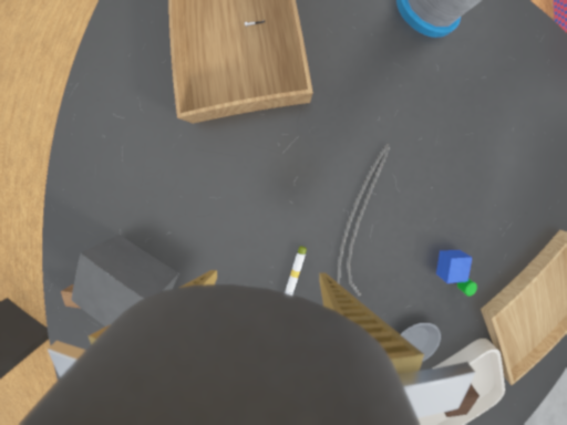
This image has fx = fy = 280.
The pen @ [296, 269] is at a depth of 34 cm.
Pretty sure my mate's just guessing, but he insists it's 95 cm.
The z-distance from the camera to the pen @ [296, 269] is 34 cm.
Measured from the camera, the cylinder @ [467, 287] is 32 cm away.
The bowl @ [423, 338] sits 36 cm from the camera.
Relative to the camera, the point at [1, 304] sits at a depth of 104 cm.
